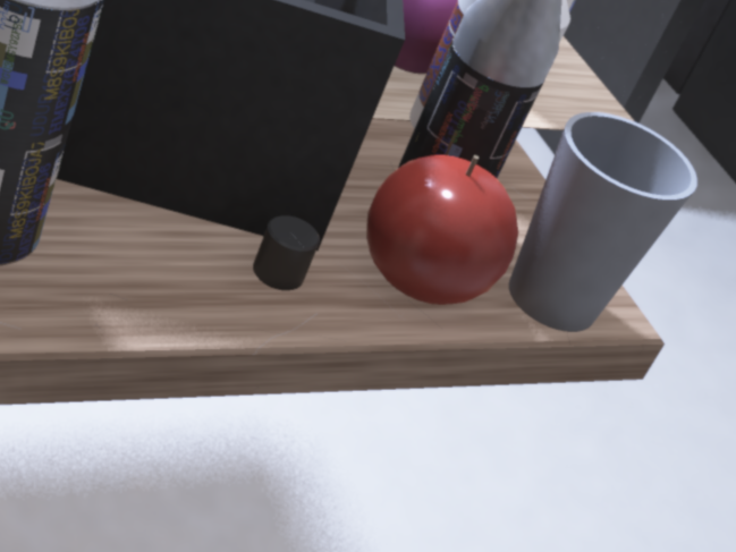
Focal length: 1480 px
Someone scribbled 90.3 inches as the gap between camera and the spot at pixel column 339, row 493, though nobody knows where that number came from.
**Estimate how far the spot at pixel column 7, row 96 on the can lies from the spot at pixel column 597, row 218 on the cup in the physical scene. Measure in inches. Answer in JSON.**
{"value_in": 10.7}

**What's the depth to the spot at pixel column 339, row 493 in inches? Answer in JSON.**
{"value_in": 68.1}

